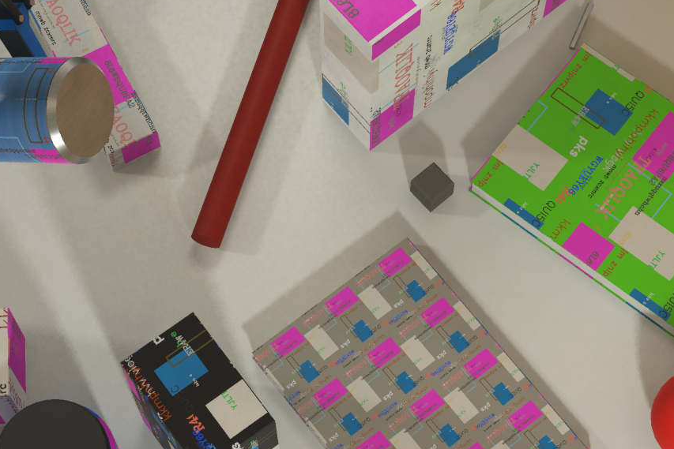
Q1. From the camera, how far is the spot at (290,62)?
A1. approximately 1579mm

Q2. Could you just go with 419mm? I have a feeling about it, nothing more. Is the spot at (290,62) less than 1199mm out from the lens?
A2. no

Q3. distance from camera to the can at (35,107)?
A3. approximately 1137mm

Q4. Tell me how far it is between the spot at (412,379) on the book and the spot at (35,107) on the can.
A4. approximately 449mm

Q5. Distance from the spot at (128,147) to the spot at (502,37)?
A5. approximately 320mm

